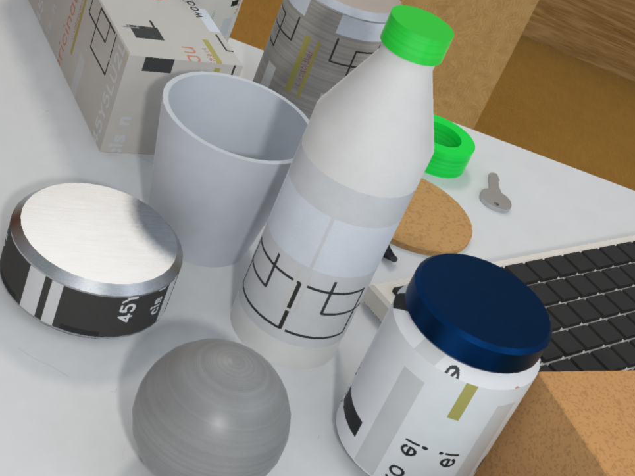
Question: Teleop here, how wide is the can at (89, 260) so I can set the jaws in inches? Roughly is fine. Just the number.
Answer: 3

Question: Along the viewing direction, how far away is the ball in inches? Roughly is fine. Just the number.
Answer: 18

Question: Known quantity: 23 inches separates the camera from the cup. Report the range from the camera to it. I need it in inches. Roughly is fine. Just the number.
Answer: 23

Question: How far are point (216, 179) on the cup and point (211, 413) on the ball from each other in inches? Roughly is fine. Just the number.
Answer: 6

